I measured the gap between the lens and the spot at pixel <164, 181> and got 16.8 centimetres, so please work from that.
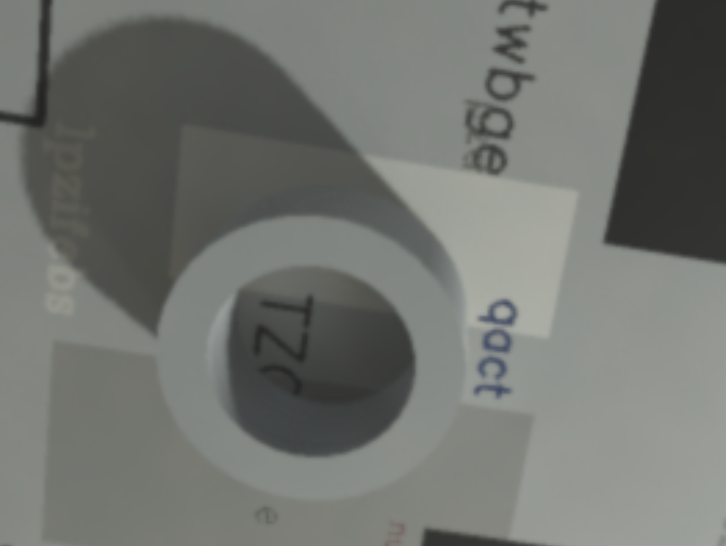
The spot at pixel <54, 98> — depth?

About 16.6 centimetres.

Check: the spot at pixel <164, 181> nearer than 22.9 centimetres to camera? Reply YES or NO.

YES.

